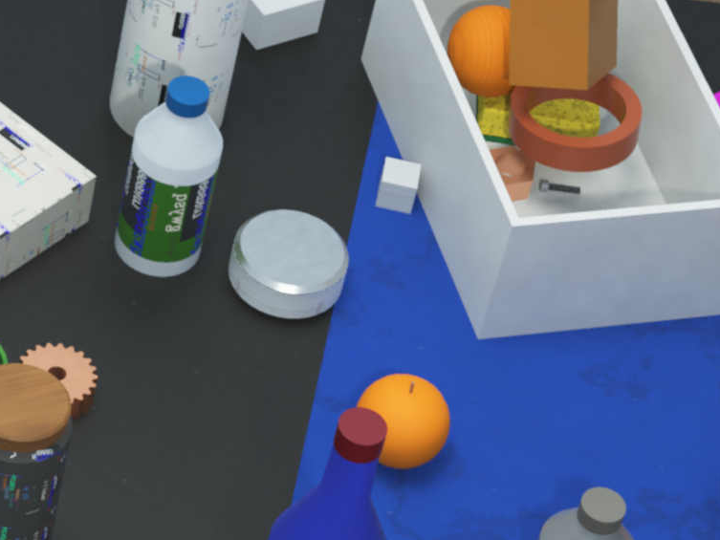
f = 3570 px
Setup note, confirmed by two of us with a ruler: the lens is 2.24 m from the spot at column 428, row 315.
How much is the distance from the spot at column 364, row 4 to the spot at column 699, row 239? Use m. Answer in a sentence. It comes to 0.34 m.
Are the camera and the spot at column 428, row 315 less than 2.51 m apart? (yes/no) Yes.
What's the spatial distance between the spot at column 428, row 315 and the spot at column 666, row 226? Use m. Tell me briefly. Straight line: 0.16 m.
